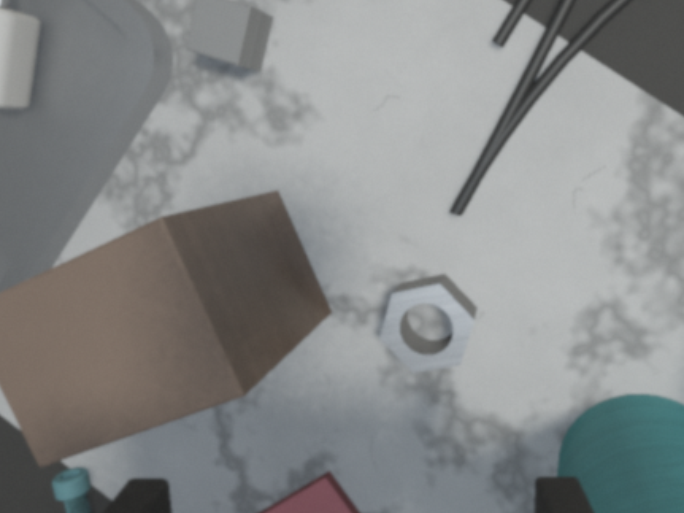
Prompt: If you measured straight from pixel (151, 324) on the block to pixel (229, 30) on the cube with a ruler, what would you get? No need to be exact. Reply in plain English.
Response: Somewhere around 9 cm.

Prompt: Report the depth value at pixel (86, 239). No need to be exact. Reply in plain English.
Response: The depth is 22 cm.

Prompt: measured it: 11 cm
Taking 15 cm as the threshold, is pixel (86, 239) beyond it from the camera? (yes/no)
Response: no

